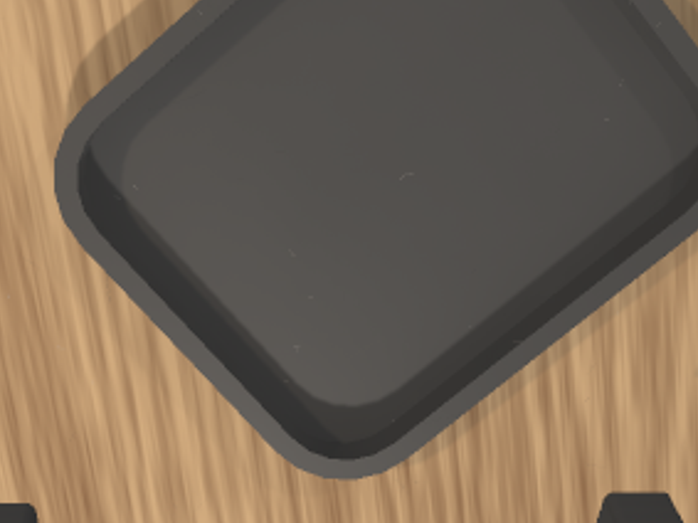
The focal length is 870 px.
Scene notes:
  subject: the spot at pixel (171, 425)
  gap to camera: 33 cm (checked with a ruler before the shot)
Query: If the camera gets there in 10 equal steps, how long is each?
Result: 3.3 cm
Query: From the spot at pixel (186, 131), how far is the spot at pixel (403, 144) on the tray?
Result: 7.6 cm
